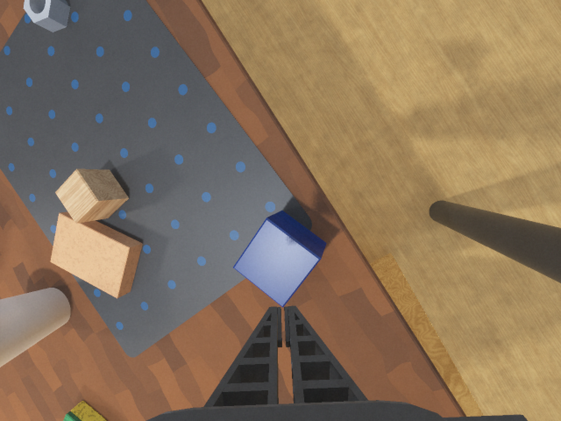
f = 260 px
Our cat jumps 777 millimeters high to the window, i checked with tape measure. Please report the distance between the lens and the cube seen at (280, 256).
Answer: It's roughly 220 millimeters from the lens.
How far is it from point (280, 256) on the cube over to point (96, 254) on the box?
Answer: 240 millimeters or so.
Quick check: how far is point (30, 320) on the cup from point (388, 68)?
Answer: 1258 millimeters or so.
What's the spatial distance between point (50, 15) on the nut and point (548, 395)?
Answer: ~1803 millimeters
